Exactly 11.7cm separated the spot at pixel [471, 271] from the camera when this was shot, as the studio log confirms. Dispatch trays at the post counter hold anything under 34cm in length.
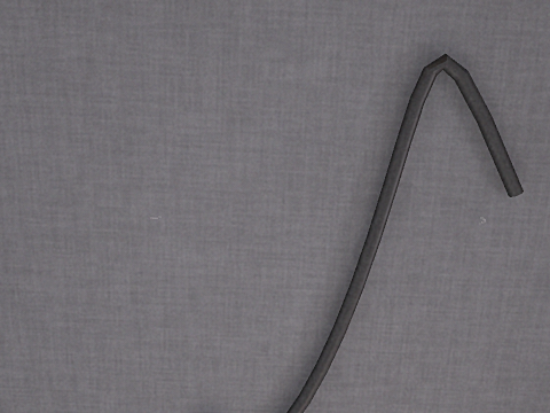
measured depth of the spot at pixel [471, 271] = 11.7cm
